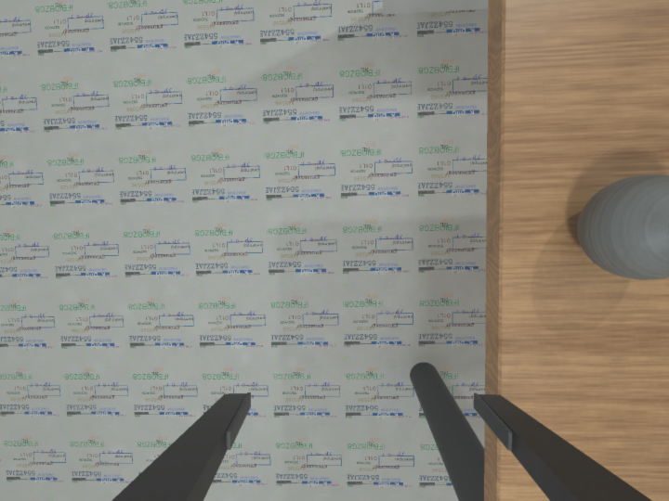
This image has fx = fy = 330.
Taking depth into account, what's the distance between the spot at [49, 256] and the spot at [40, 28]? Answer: approx. 73.1 cm
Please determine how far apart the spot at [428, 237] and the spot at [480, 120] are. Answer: approx. 38.9 cm
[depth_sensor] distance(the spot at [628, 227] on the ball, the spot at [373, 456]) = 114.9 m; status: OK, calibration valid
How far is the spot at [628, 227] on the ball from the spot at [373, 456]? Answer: That 114.9 m doesn't fit this picture. I'd estimate 114.9 cm.
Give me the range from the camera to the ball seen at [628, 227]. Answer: approx. 20.4 cm
